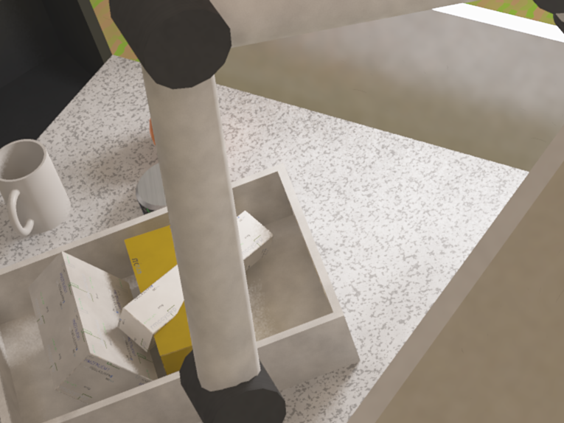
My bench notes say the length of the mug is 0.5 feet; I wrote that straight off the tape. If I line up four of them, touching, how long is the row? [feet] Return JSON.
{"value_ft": 2}
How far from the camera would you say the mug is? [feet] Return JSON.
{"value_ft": 12.1}
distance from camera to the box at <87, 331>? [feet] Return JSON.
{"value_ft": 11.1}
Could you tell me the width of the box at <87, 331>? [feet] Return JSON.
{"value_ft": 0.4}
